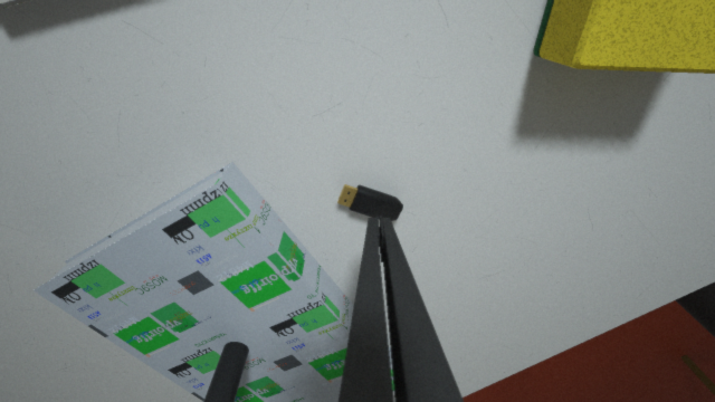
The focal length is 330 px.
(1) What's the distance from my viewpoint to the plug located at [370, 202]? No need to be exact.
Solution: Around 22cm.
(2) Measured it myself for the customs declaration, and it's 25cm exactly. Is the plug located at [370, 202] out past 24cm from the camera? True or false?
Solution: True.
